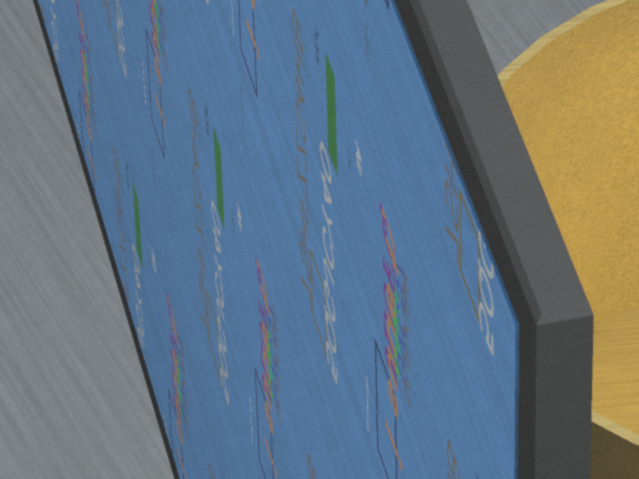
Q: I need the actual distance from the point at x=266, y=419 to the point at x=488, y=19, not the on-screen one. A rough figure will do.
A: 54 centimeters
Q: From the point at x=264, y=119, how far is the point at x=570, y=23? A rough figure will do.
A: 41 centimeters
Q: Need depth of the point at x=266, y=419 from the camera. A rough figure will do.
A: 91 centimeters
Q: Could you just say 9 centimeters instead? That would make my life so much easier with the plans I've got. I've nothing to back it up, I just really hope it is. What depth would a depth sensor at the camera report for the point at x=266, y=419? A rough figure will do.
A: 91 centimeters
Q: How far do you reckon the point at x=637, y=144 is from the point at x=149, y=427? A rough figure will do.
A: 16 centimeters
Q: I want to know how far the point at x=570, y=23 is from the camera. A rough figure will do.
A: 125 centimeters
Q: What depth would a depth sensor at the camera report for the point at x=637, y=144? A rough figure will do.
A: 129 centimeters
